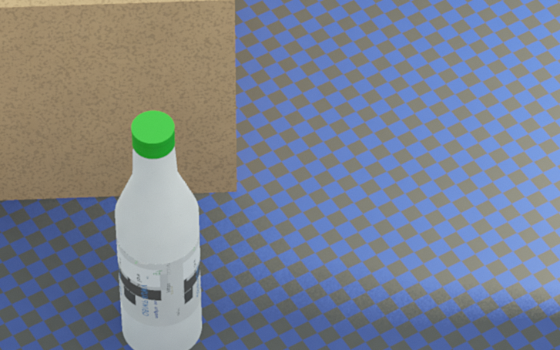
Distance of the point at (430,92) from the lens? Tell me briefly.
Looks like 2.25 m.
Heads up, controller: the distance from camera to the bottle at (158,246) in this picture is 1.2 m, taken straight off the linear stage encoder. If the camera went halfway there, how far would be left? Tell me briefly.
Going by the figure you gave, it's 0.6 m.
